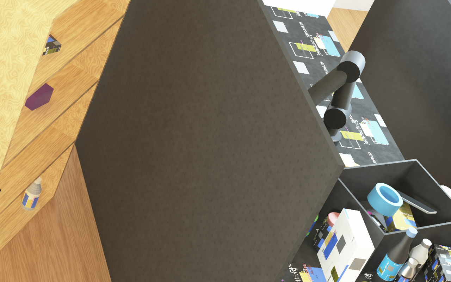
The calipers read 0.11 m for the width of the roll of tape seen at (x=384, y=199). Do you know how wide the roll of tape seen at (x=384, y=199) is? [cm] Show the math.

Physical size ≈ 11.0 cm (given)
Answer: 11.0 cm
